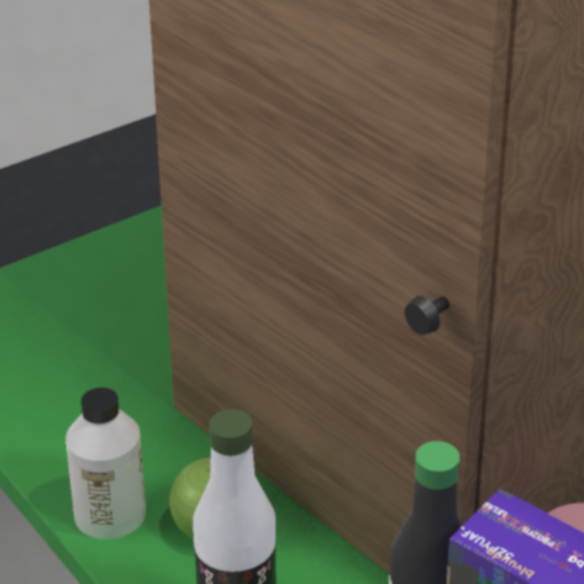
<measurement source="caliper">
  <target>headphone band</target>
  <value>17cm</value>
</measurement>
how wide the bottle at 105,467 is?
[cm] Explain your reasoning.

Distance ≈ 135.1 cm
Endpoints: (70, 467), (141, 459)
Apparent size = √((141 − 70)² + (467 − 459)²) = 71 px
Focal length ≈ 1660 px
Physical size = distance × apparent size ÷ focal length = 135.1 × 71 ÷ 1660 = 5.8 cm
